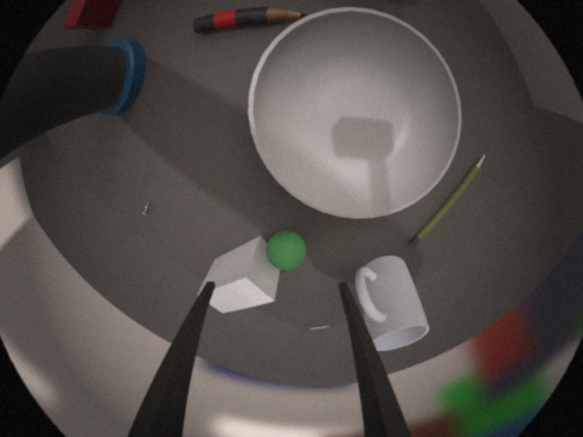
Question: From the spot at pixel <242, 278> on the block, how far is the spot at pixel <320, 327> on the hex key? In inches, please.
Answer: 9.1

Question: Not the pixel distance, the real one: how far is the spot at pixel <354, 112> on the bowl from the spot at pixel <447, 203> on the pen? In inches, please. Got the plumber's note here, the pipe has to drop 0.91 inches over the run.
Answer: 5.3

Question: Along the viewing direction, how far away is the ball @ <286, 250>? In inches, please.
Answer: 6.8

